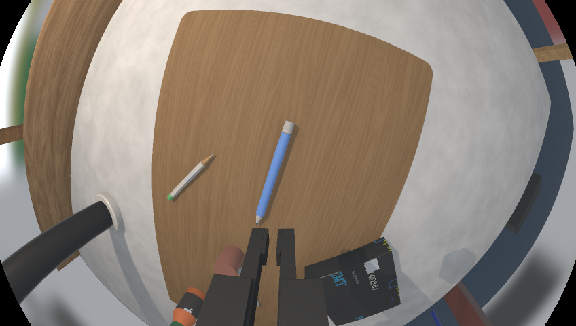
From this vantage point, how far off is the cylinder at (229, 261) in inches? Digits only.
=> 8.6
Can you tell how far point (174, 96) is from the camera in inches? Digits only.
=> 8.3
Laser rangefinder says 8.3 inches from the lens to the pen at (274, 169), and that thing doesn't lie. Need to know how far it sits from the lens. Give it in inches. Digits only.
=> 8.3
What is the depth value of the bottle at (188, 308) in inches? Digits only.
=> 9.6
